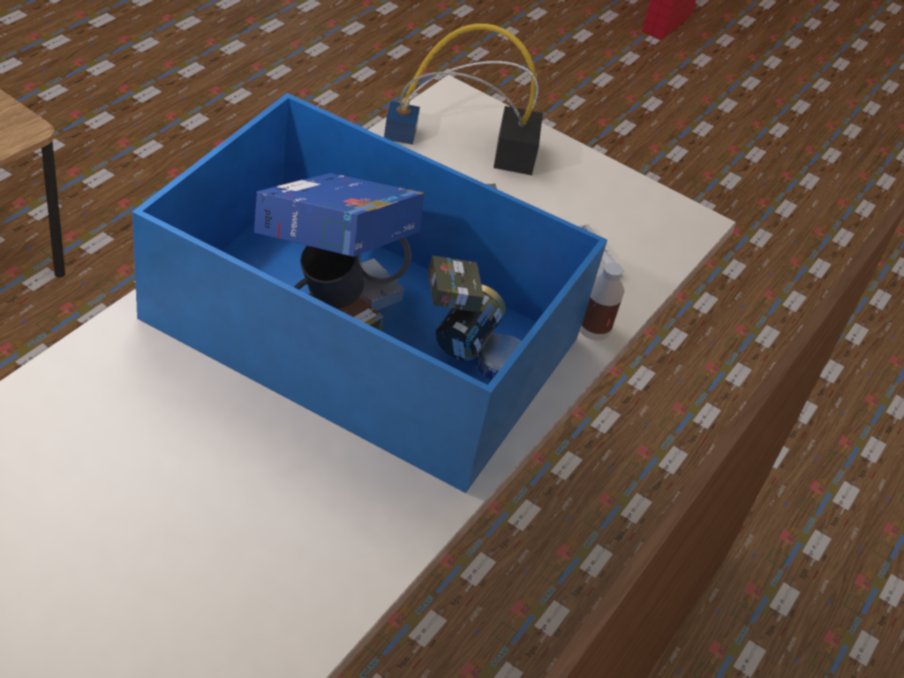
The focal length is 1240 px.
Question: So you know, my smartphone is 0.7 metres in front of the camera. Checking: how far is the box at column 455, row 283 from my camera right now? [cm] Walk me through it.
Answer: Real span ≈ 8.2 cm
Endpoints: (429, 279), (481, 288)
Span in the image = √((481 − 429)² + (288 − 279)²) = 53 px
Depth = focal length × real span ÷ span in the image = 1240 × 8.2 ÷ 53 = 191.8 cm
